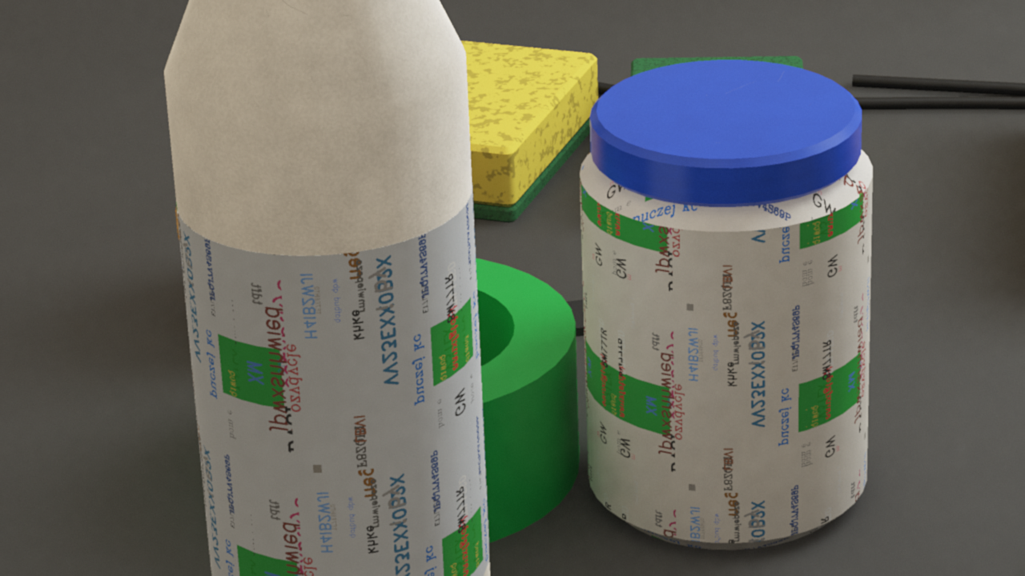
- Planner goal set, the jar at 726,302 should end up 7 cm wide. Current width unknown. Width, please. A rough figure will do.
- Approx. 8 cm.
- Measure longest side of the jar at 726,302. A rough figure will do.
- Approx. 15 cm.
